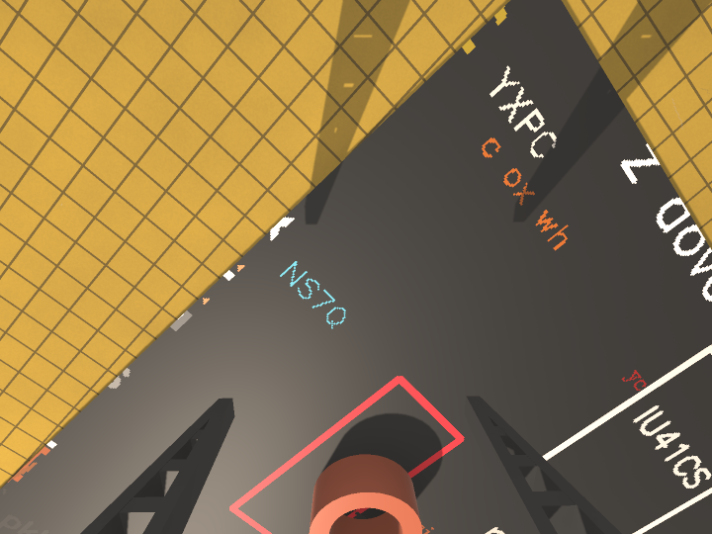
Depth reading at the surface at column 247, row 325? ~13.5 cm
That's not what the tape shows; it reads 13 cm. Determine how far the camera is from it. 13 cm
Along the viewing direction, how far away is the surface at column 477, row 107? ~11 cm
